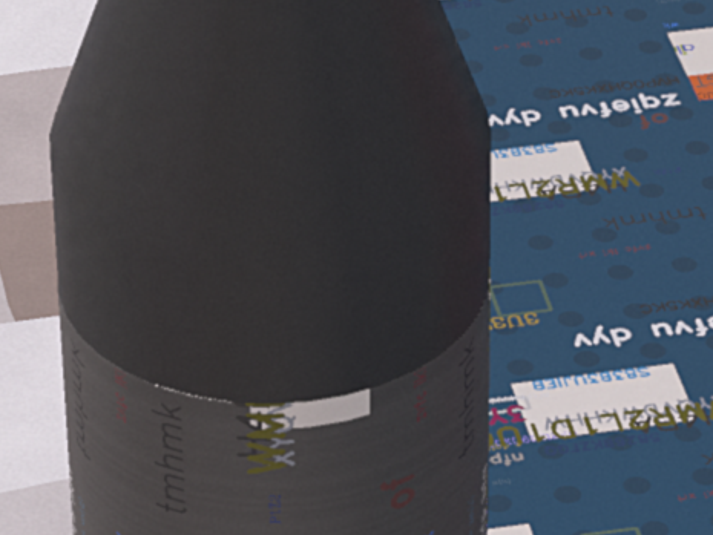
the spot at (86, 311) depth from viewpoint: 547 millimeters
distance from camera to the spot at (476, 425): 566 millimeters
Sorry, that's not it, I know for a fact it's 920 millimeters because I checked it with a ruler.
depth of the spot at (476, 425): 920 millimeters
